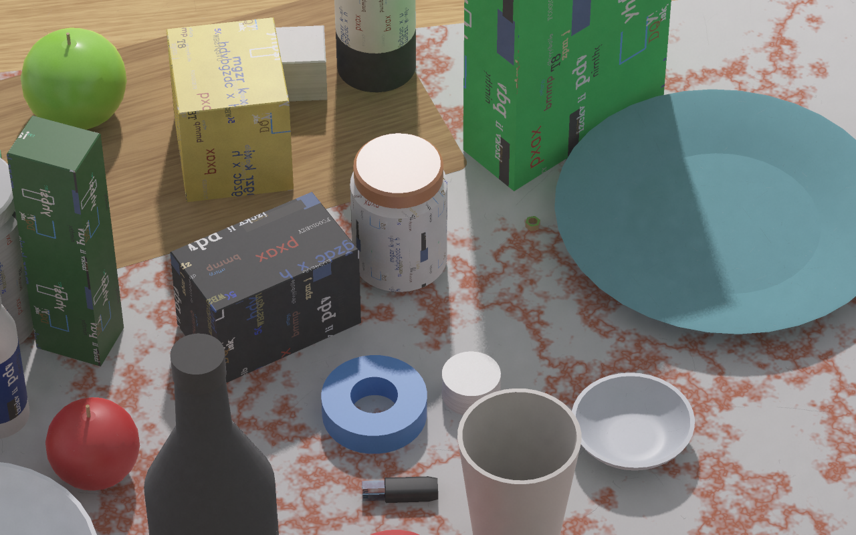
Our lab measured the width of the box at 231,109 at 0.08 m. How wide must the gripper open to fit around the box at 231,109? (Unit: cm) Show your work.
Real size = 8.0 cm (given)
So the width is 8.0 cm.
